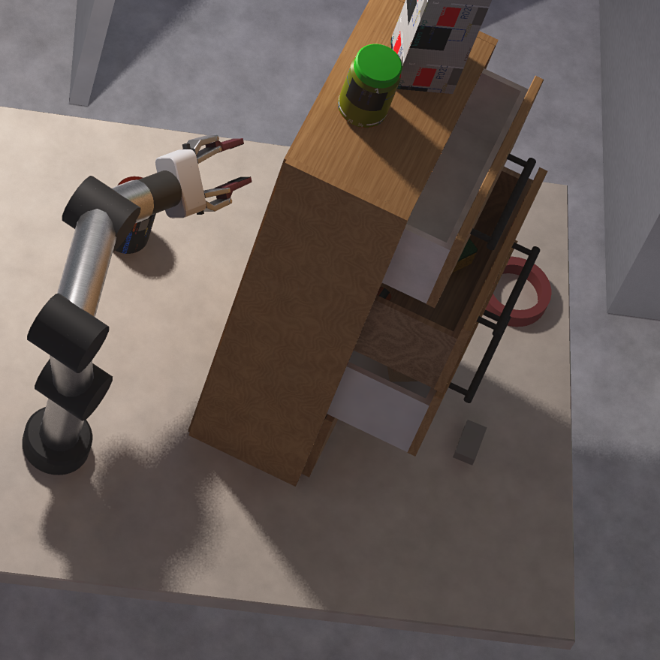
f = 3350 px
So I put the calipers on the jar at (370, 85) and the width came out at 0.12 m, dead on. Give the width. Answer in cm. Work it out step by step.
True size = 12.0 cm (from the question)
There's nothing to calculate: the width is 12.0 cm.
